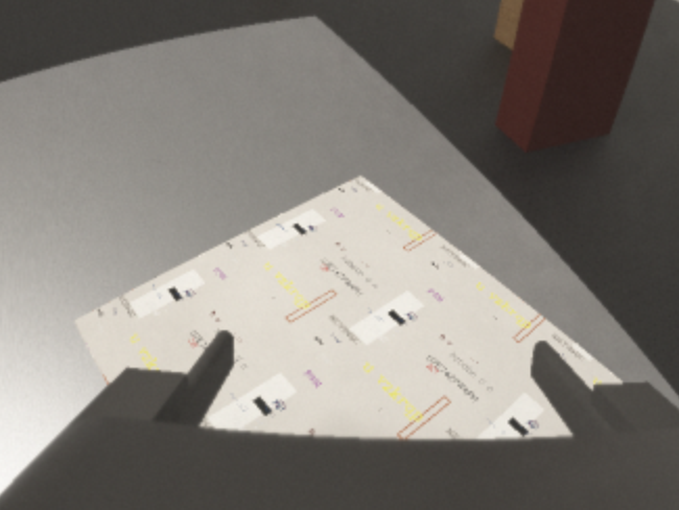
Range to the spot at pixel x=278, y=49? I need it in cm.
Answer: 64.4 cm
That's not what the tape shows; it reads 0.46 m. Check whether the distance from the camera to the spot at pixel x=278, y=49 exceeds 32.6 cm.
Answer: yes
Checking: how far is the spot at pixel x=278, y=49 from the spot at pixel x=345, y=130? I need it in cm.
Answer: 14.6 cm
